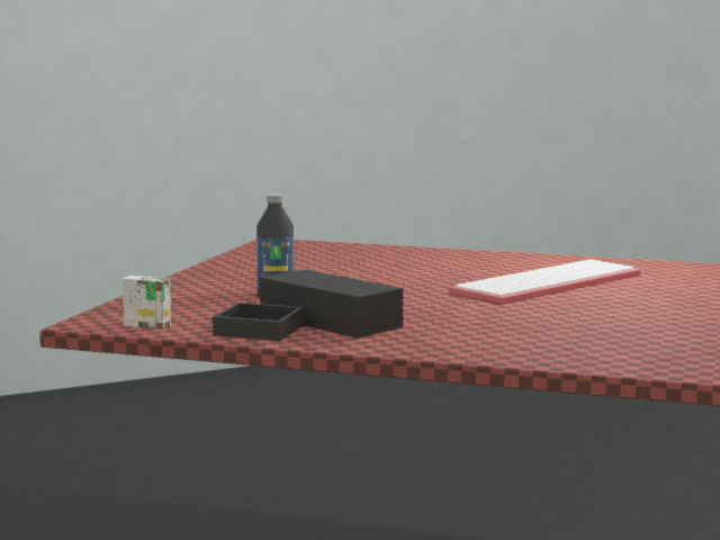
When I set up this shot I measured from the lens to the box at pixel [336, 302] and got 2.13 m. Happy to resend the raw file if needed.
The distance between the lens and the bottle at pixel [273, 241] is 2.39 m.
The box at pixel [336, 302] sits 2.13 m from the camera.
